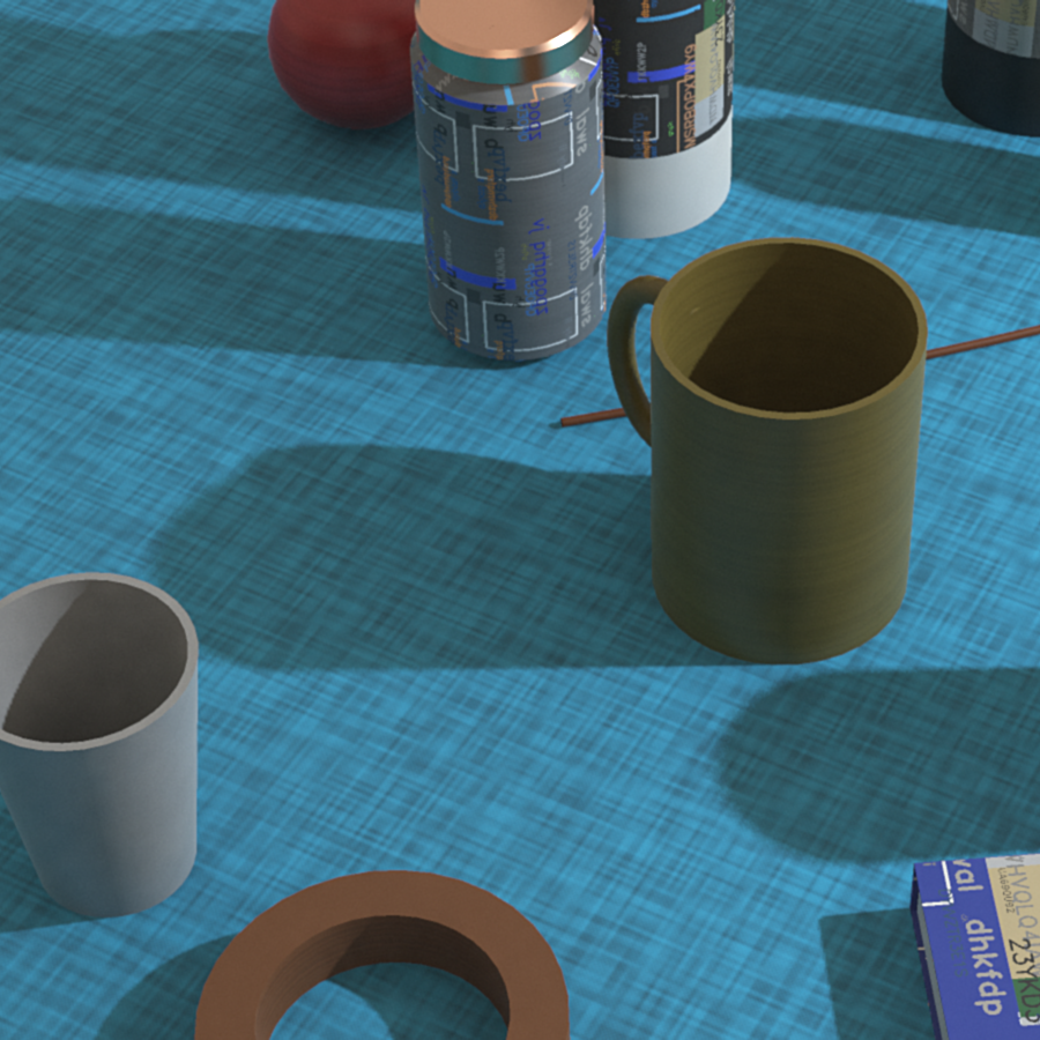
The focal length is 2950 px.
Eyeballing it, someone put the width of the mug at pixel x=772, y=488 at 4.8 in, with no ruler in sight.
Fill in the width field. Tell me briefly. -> roughly 3.6 in
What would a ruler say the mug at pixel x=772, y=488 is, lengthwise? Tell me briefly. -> Around 5.7 in long.
